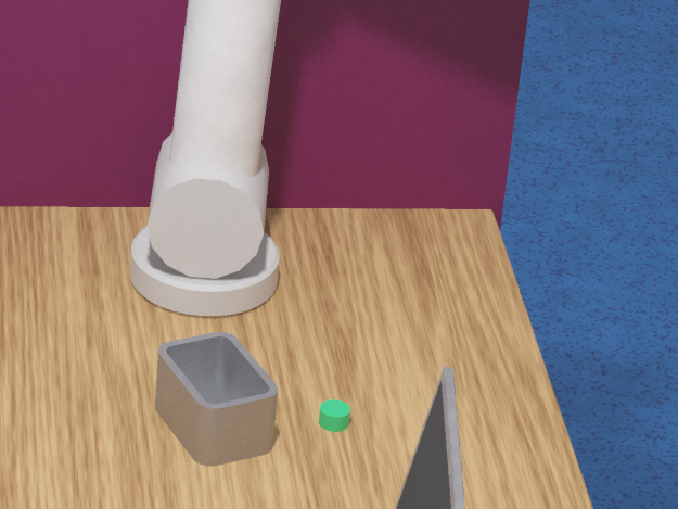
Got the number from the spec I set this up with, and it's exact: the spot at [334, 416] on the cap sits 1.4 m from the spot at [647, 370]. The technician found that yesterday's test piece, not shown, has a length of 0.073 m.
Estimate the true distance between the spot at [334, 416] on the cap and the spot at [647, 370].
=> 1.4 m
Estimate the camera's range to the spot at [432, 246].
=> 2.1 m
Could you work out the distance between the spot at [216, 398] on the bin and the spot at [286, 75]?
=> 0.3 m
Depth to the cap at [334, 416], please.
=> 1.9 m
